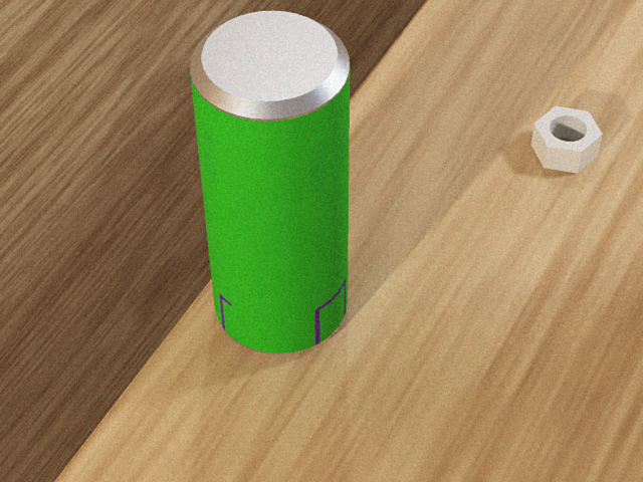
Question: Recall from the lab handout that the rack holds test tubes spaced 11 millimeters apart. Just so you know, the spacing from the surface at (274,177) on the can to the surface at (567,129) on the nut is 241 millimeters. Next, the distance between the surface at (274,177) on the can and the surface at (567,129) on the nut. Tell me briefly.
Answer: It comes to 241 millimeters.

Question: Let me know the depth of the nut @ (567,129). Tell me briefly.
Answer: 759 millimeters from the camera.

